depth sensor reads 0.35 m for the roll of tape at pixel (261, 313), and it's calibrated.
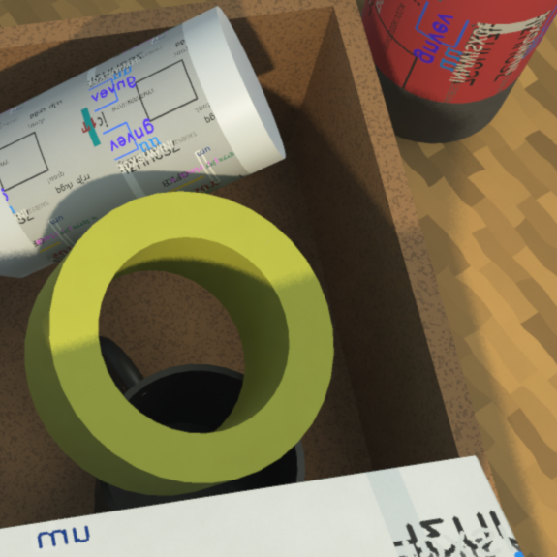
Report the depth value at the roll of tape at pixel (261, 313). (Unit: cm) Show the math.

Distance = 35.0 cm (your figure)
No estimate is needed, so the answer is 35.0 cm.
